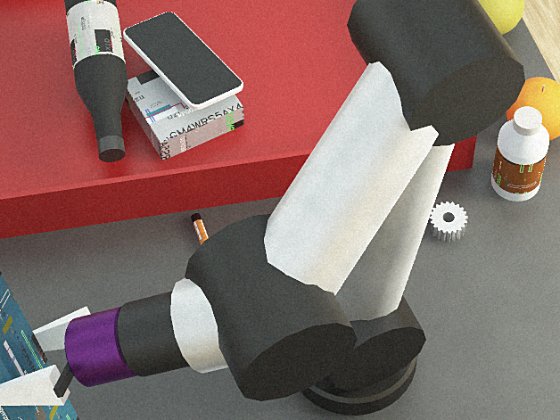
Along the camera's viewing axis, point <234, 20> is 1.87 metres out.
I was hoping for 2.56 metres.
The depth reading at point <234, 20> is 1.87 metres.
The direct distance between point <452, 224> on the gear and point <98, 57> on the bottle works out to 0.44 metres.
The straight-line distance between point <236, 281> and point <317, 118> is 0.6 metres.
